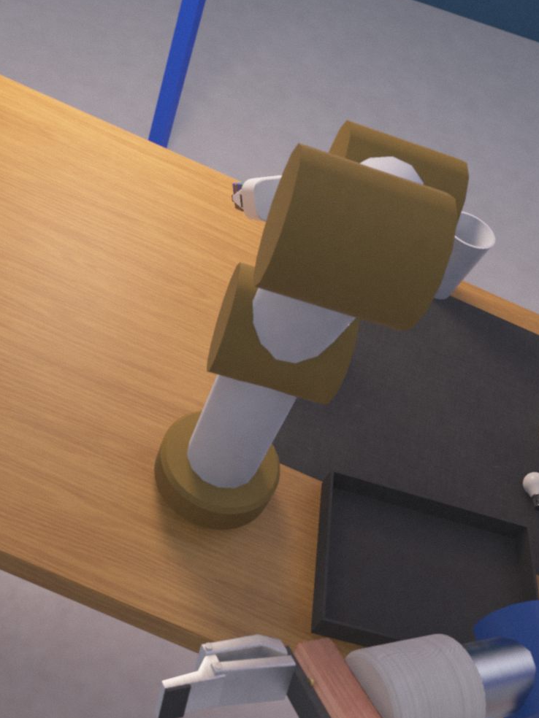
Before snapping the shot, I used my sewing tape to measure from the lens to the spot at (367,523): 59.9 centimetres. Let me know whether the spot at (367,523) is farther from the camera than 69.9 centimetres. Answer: No
